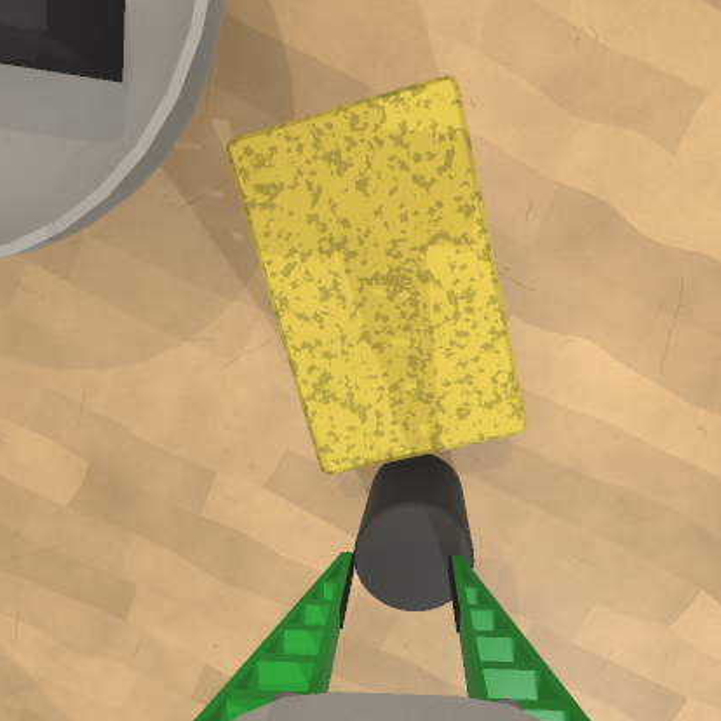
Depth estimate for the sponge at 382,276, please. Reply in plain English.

The sponge at 382,276 sits 145 mm from the camera.

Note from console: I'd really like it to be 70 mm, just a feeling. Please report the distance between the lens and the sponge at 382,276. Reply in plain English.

Along the camera's viewing axis, the sponge at 382,276 is 145 mm out.

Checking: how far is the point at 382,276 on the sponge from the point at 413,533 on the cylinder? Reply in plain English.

The 3D distance between the point at 382,276 on the sponge and the point at 413,533 on the cylinder comes to 80 mm.

